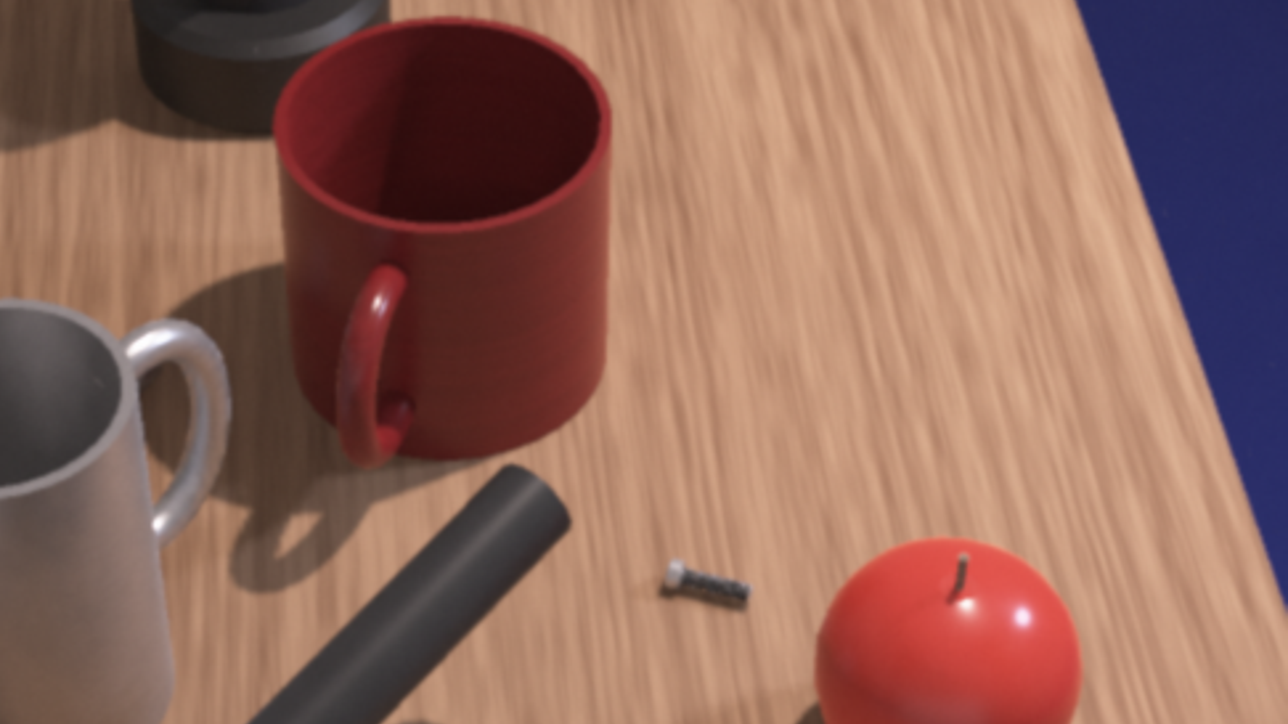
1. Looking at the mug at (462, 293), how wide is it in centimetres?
Around 8 centimetres
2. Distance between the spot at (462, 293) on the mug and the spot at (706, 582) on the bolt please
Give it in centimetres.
Around 10 centimetres
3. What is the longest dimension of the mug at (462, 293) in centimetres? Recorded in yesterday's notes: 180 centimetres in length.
I think there's been a mix-up: it looks like 12 centimetres, not 180 centimetres.
